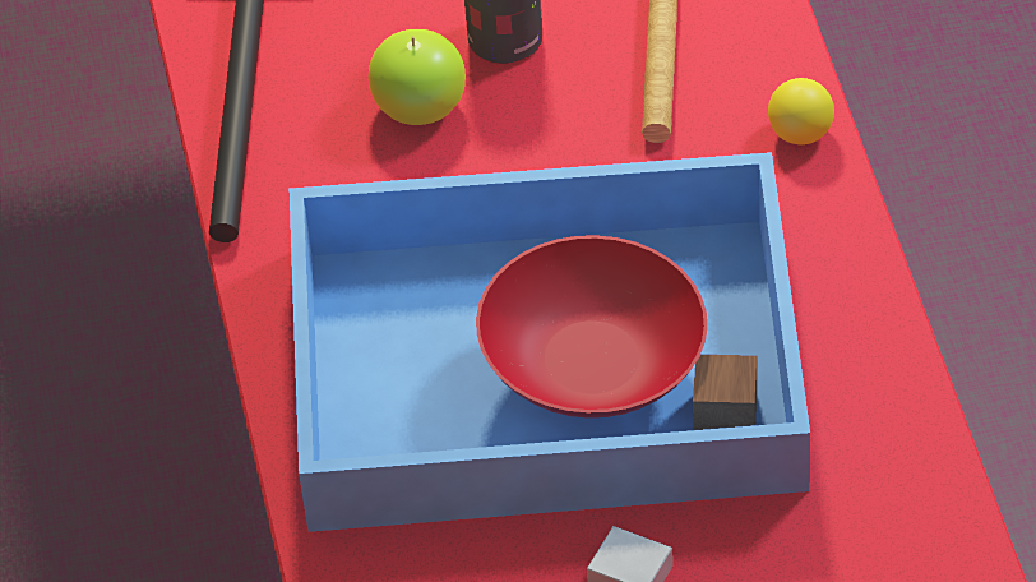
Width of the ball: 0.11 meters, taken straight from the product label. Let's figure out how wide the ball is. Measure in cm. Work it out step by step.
True span = 11.0 cm (your figure)
So the width is 11.0 cm.
